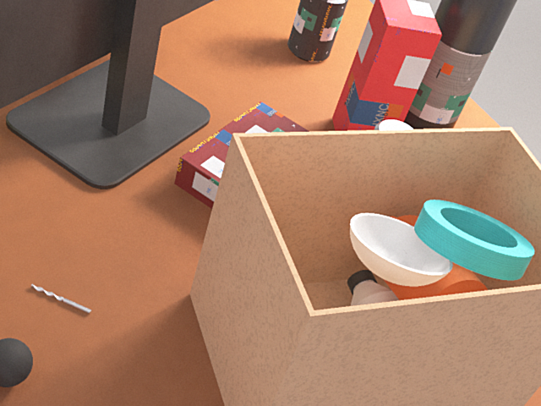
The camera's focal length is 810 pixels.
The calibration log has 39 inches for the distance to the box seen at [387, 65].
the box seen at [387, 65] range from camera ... 39 inches
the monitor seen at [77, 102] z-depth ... 39.7 inches
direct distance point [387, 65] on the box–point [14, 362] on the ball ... 21.9 inches
